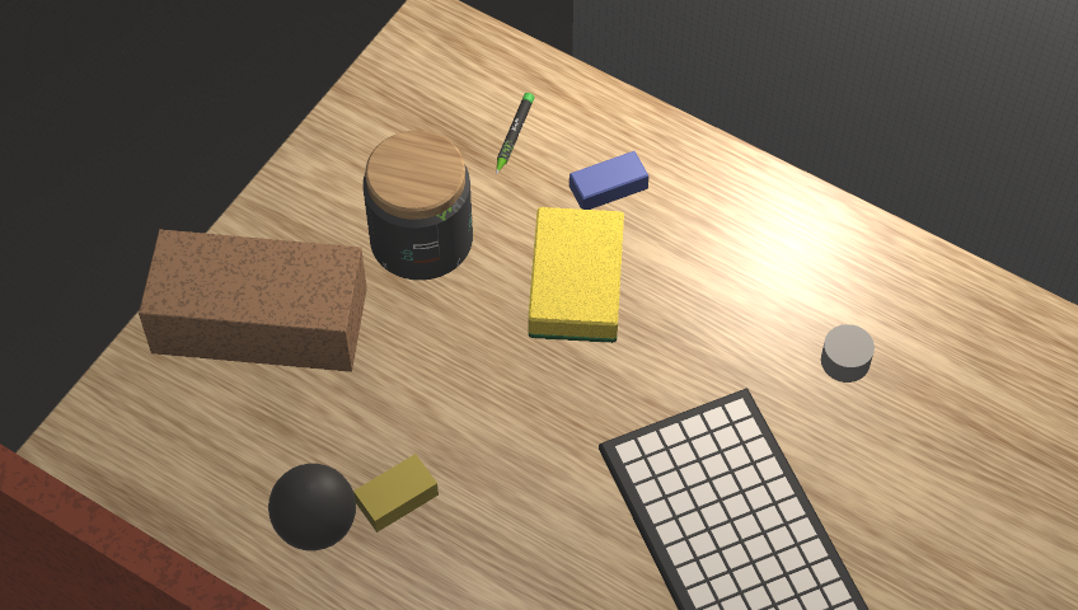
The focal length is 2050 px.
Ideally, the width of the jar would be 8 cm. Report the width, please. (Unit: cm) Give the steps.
Depth ≈ 165.0 cm
Edges: (366, 209), (470, 202)
Apparent size = sqrt((470 - 366)^2 + (209 - 202)^2) = 104 px
Actual size = depth * apparent size / focal length = 165.0 * 104 / 2050 = 8.4 cm
